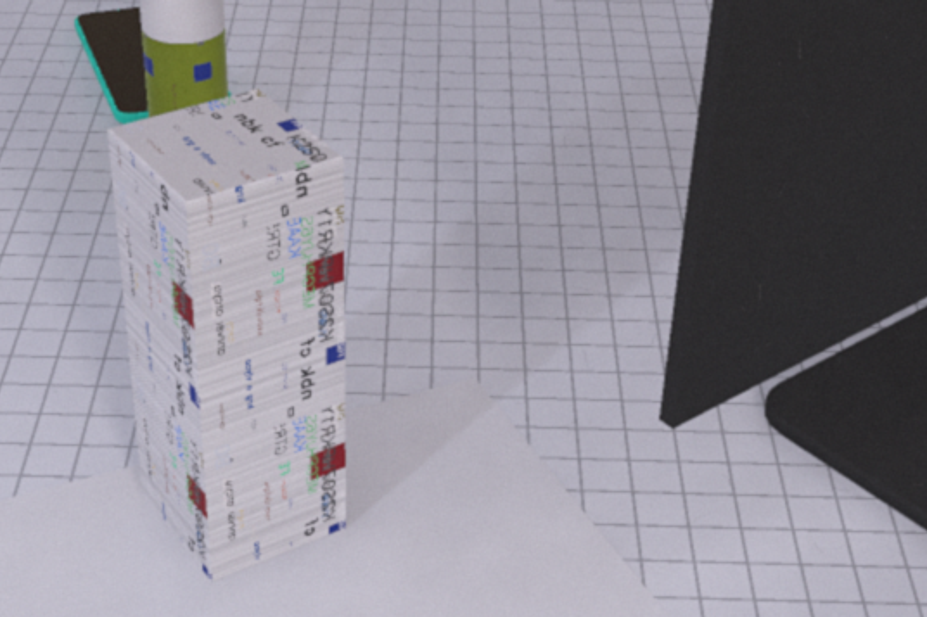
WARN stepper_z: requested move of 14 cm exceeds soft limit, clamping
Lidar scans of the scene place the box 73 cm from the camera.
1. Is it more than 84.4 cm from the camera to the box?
Nope.
